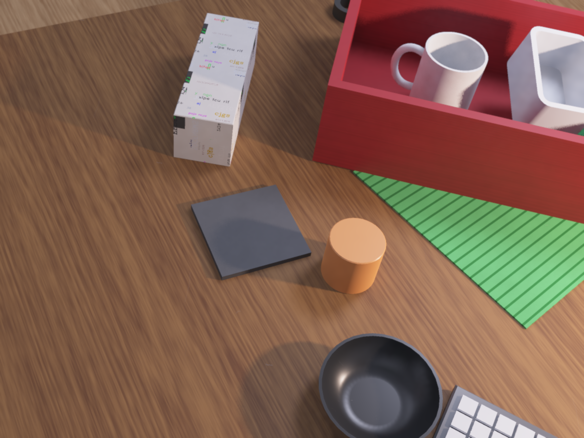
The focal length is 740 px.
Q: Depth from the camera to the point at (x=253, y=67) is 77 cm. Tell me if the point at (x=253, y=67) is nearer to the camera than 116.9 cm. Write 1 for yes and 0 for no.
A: 1
